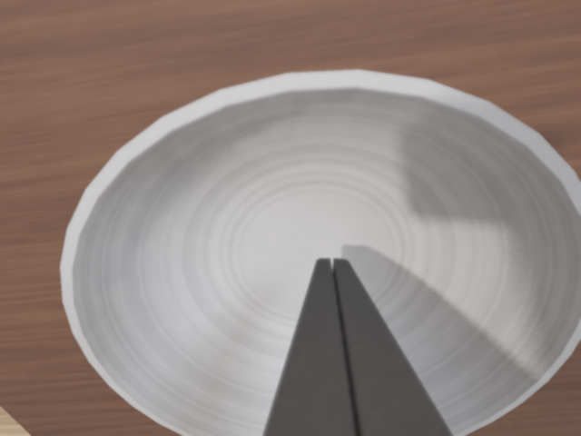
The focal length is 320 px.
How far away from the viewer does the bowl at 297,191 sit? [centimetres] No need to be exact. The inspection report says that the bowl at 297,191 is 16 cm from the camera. 16
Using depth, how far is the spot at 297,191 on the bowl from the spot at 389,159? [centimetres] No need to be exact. 5
